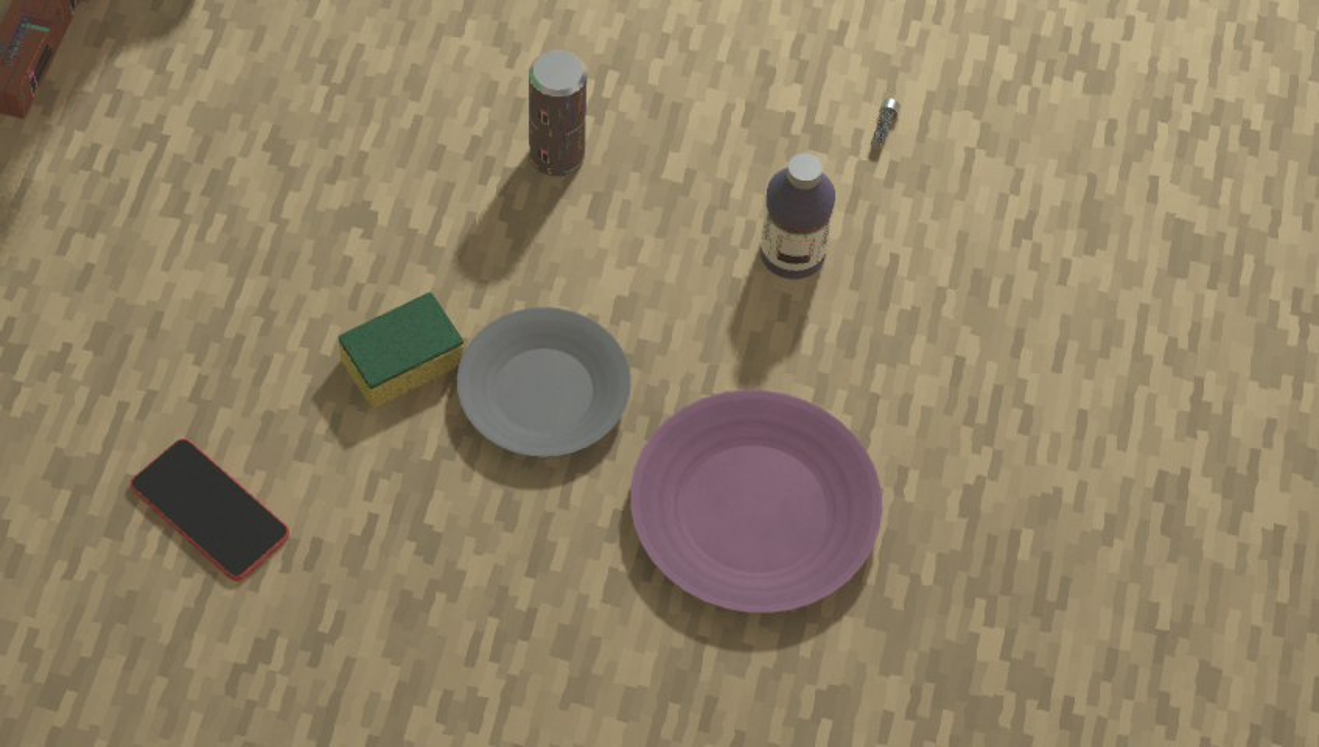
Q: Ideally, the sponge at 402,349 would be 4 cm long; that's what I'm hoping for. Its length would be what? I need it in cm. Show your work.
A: Distance ≈ 234.2 cm
Endpoints: (351, 374), (452, 324)
Apparent size = √((452 - 351)² + (374 - 324)²) = 113 px
Focal length ≈ 2620 px
Real size = distance · apparent size / focal length = 234.2 · 113 / 2620 = 10.1 cm
